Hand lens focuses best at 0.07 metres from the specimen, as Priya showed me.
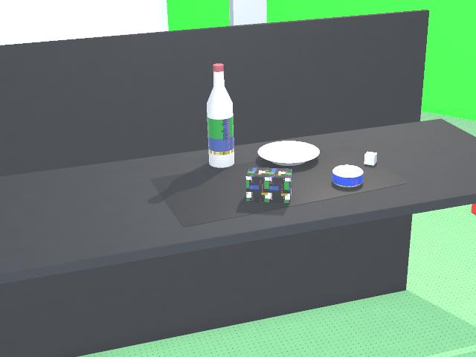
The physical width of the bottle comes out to 0.07 metres.
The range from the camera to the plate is 2.13 metres.
